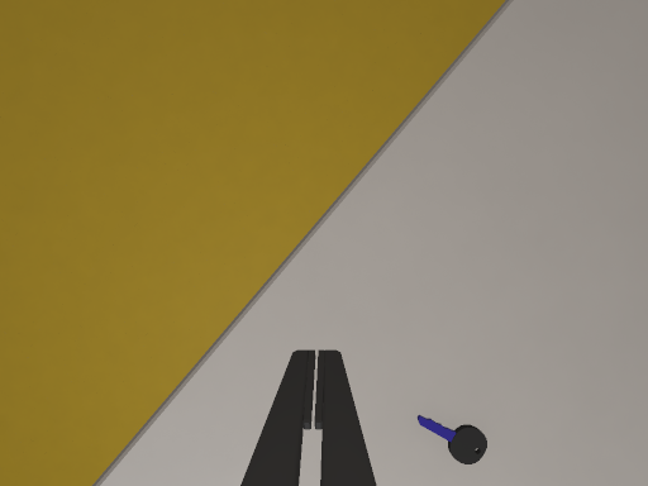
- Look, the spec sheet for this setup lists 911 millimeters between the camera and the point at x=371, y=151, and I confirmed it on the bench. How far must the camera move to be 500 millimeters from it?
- Going by the figure you gave, it's 411 millimeters.
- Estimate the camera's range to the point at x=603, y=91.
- 193 millimeters from the camera.
